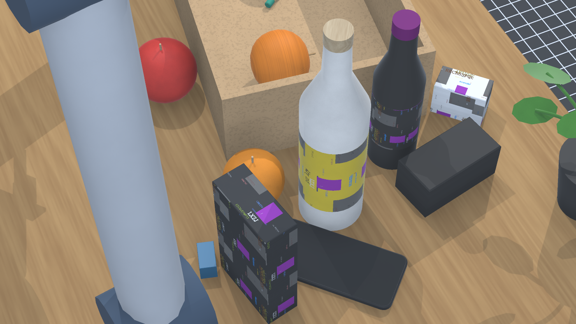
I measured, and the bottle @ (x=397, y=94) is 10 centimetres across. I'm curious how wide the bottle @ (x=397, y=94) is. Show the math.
Physical size ≈ 10.0 cm (your figure)
There's nothing to calculate: the width is 10.0 cm.
